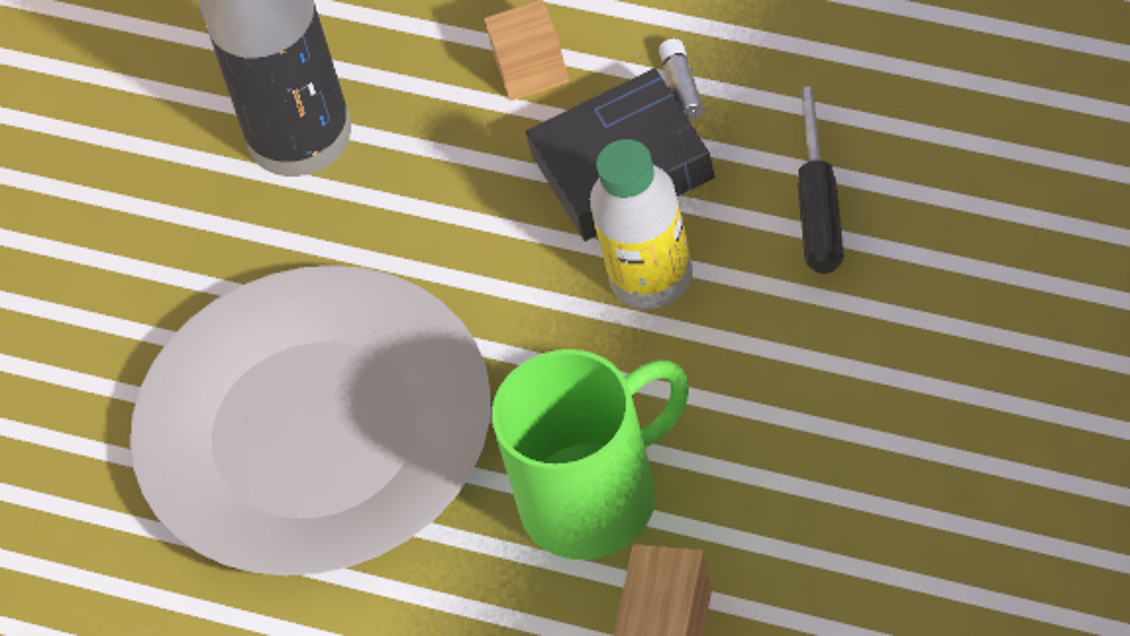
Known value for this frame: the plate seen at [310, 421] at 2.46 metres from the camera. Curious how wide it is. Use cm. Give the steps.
Depth = 246.0 cm (your figure)
Endpoints: (139, 484), (481, 356)
Span in the image = √((481 - 139)² + (484 - 356)²) = 365 px
Focal length ≈ 5420 px
Real span = depth × span in the image / focal length = 246.0 × 365 / 5420 = 16.6 cm
